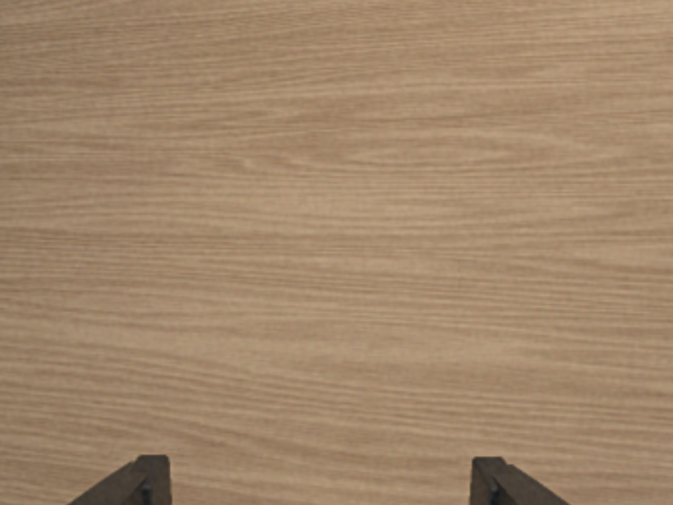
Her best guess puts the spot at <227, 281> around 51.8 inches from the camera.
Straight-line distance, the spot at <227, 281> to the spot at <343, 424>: 3 inches.
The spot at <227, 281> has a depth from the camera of 9 inches.
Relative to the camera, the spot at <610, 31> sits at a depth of 10.3 inches.
